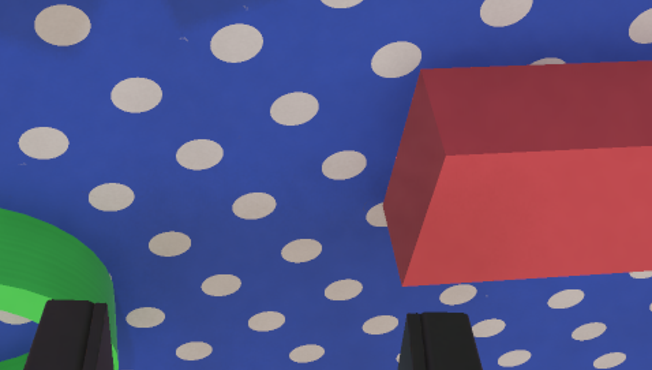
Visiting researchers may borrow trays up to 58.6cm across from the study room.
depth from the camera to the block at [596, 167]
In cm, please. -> 26.5
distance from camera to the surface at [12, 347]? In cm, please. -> 33.9
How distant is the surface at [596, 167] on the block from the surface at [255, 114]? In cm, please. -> 8.3
